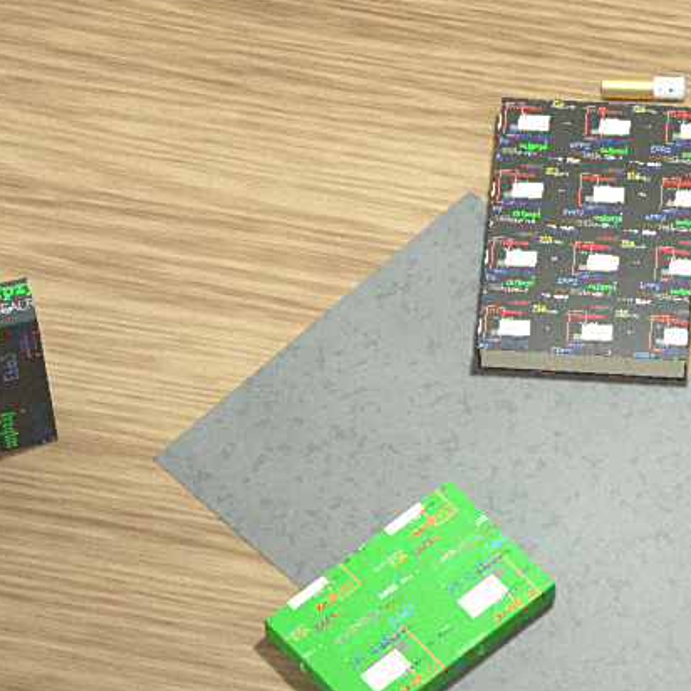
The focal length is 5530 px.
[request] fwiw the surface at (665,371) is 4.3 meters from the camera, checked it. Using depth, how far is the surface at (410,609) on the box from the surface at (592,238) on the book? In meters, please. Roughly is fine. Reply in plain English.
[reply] Going straight from the surface at (410,609) on the box to the surface at (592,238) on the book covers 0.4 meters.
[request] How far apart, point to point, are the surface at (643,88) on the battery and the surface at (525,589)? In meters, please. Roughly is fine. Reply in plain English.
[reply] From the surface at (643,88) on the battery to the surface at (525,589) it is 0.5 meters.
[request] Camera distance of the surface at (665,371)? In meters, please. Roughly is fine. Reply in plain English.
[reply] The depth at the surface at (665,371) is 4.3 meters.
